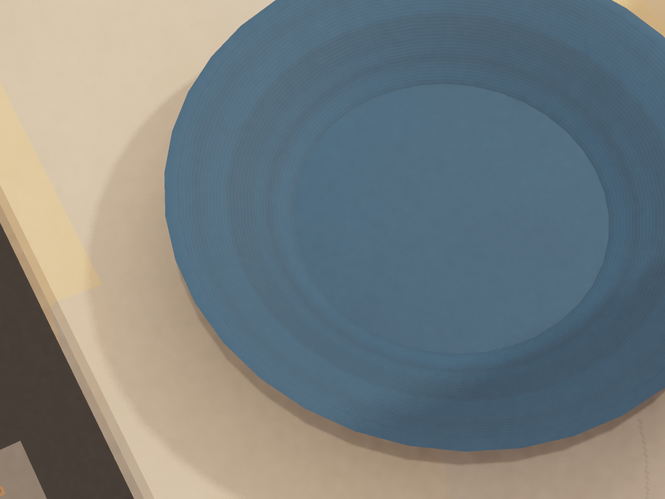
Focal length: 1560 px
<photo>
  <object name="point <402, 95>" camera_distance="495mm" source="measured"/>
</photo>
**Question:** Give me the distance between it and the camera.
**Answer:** 495mm

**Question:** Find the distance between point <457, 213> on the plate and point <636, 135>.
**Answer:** 61mm

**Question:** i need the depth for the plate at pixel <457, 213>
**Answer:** 473mm

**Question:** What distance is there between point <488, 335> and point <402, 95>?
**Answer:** 88mm

